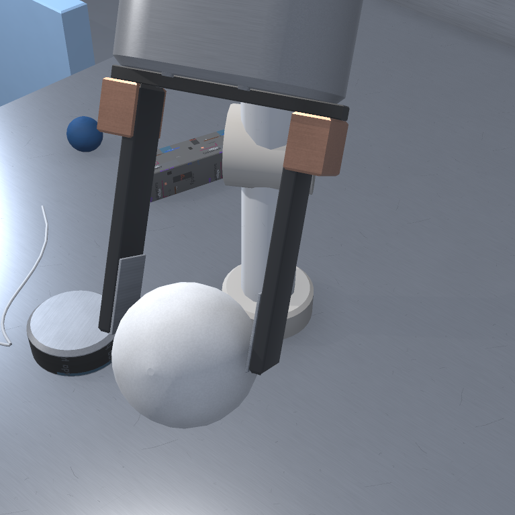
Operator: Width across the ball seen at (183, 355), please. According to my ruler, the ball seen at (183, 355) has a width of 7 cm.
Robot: 7 cm wide.
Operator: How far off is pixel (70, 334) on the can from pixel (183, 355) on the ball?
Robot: 50.2 cm
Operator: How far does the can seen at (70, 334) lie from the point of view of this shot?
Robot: Depth: 86 cm.
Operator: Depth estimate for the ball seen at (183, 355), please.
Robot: That's 39.9 cm.
